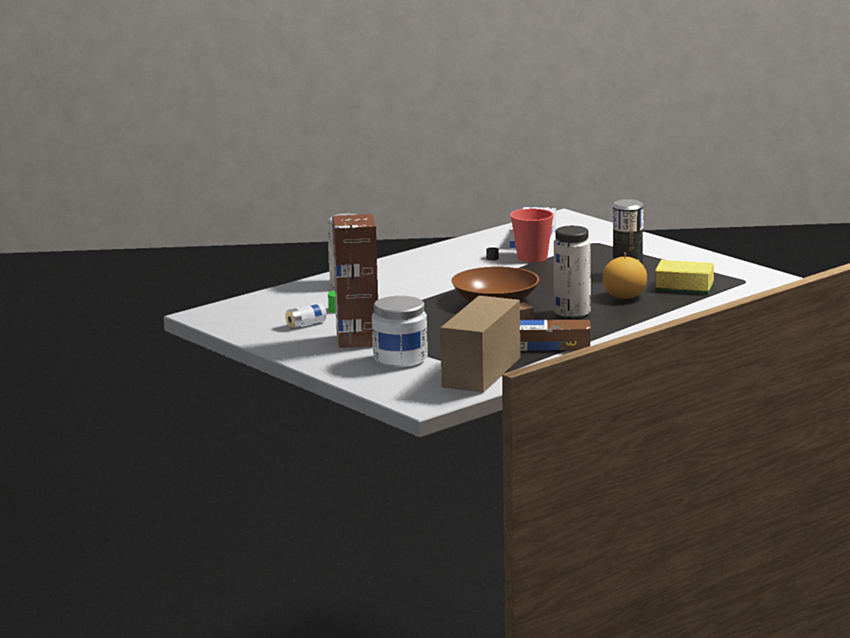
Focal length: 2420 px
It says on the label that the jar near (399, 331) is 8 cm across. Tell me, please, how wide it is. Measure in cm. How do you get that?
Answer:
True span ≈ 8.0 cm, as given
No estimate is needed, so the answer is 8.0 cm.
